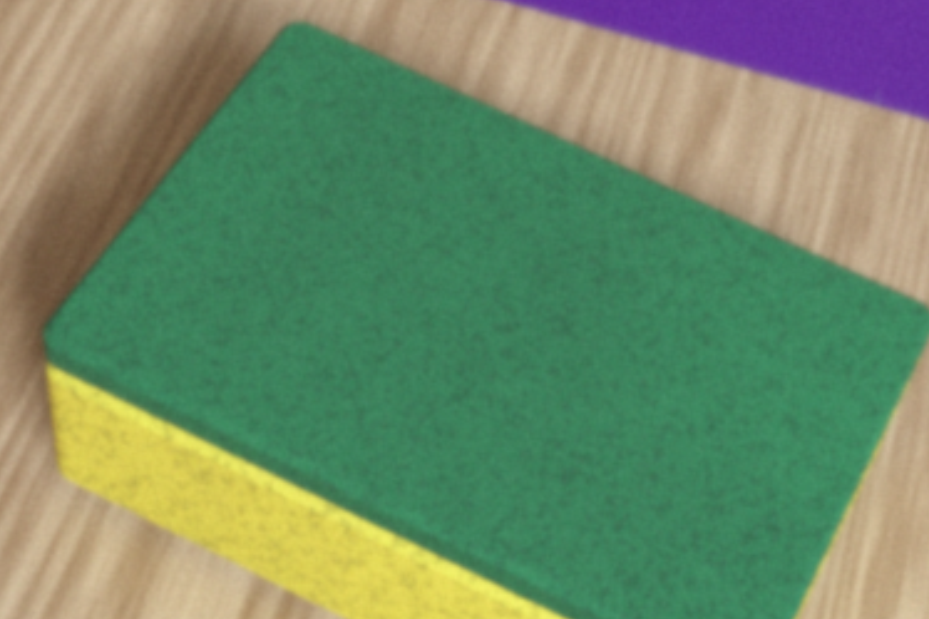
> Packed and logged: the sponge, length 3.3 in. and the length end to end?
3.3 in
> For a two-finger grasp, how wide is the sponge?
2.3 in
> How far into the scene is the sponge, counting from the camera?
9.3 in
